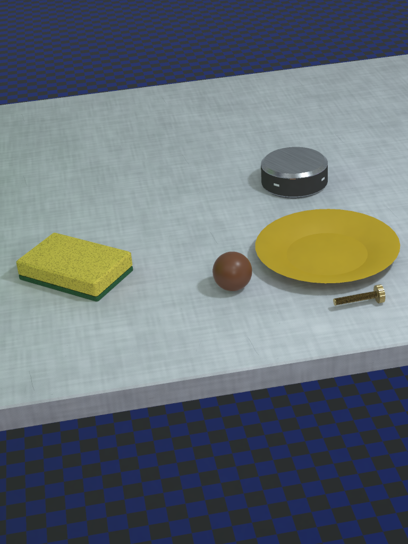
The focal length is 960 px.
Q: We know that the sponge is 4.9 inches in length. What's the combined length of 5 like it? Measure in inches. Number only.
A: 24.5
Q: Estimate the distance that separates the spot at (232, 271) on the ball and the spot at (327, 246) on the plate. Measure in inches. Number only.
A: 6
